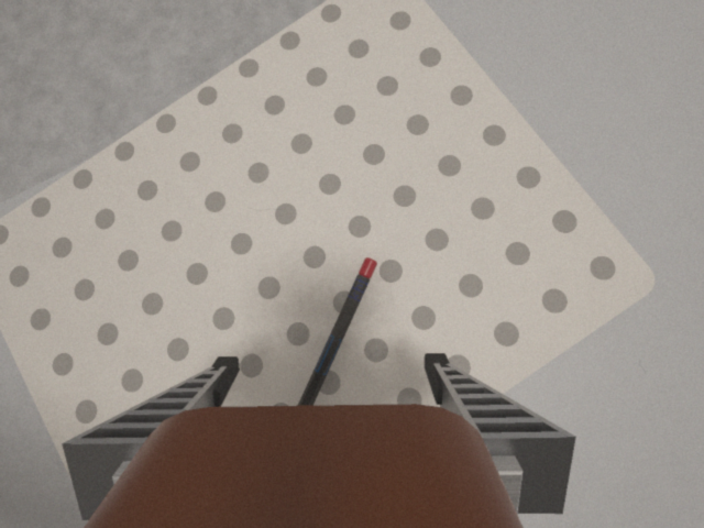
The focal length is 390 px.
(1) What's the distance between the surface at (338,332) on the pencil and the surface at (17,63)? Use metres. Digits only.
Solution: 1.685
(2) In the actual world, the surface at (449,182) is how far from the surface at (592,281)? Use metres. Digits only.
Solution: 0.106
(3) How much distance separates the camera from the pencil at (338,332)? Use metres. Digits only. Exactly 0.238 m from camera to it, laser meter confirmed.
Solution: 0.238
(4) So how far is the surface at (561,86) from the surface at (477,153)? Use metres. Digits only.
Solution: 0.073
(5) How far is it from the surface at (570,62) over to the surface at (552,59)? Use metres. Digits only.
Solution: 0.011
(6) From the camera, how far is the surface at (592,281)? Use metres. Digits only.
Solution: 0.237
